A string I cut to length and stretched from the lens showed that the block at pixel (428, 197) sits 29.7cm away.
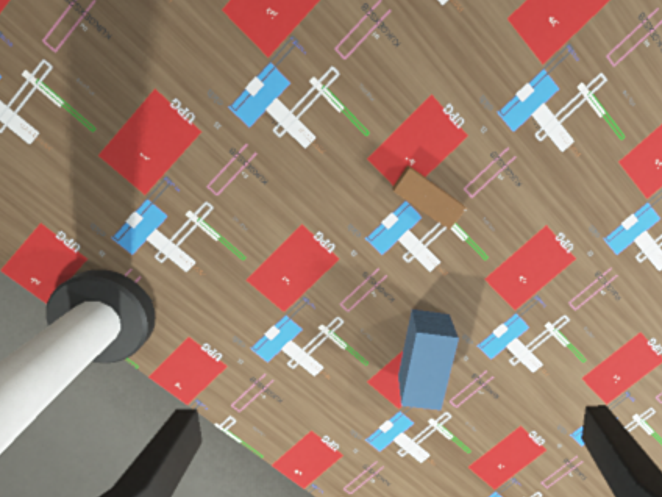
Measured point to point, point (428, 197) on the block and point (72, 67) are 23.7cm apart.
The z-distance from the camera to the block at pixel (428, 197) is 29.7cm.
